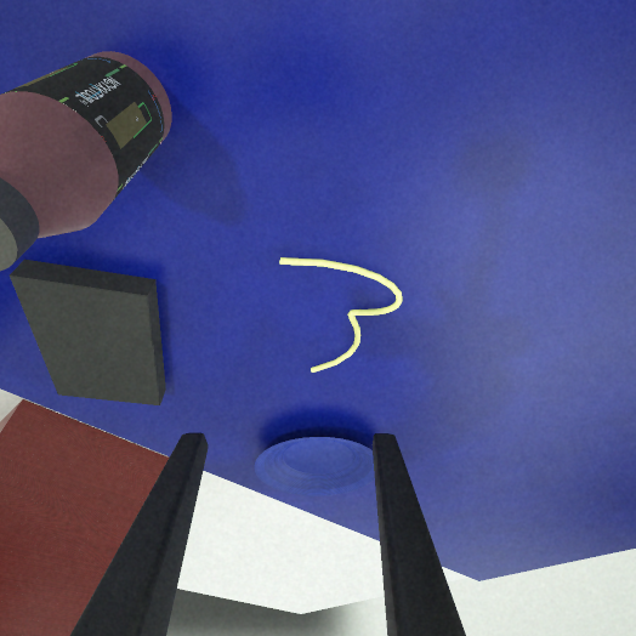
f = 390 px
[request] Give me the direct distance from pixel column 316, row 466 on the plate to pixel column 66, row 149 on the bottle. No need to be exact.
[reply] 45 centimetres.
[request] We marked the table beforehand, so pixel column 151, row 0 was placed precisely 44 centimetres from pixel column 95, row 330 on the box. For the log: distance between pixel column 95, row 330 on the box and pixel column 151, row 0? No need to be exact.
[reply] 44 centimetres.
